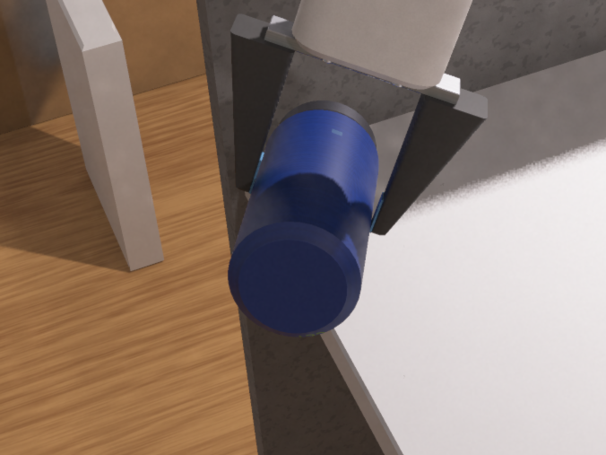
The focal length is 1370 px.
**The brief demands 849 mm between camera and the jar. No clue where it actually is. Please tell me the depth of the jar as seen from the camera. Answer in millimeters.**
The jar has a depth from the camera of 612 mm.

